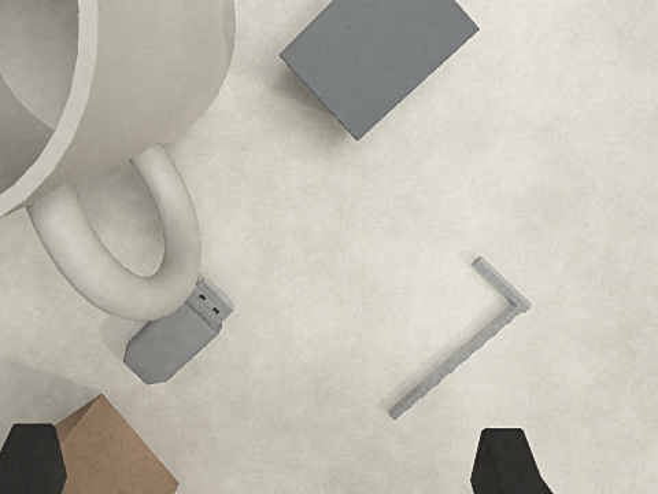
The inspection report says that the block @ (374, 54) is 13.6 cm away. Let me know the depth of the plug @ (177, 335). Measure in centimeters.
17.6 cm

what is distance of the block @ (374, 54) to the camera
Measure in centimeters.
13.6 cm

